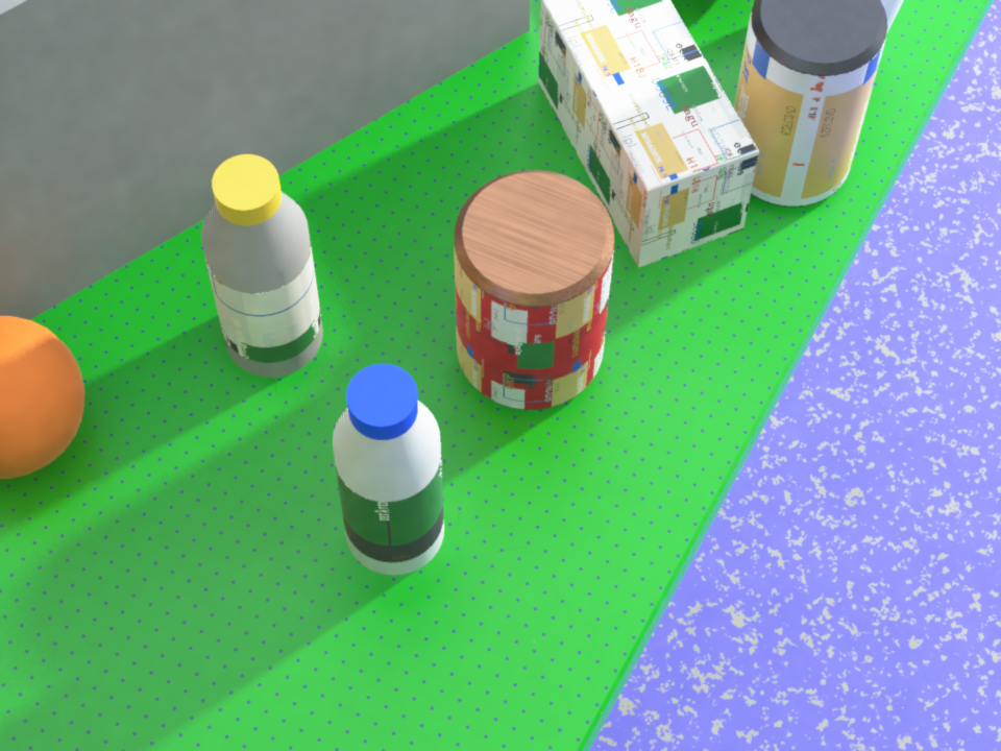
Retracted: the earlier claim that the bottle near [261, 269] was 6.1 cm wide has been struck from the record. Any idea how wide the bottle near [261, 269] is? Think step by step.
Distance from the camera ≈ 95.2 cm
Opposite edges: (209, 274), (312, 257)
Apparent size = √((312 − 209)² + (274 − 257)²) = 104 px
Focal length ≈ 2030 px
Physical size = distance from the camera × apparent size / focal length = 95.2 × 104 / 2030 = 4.9 cm
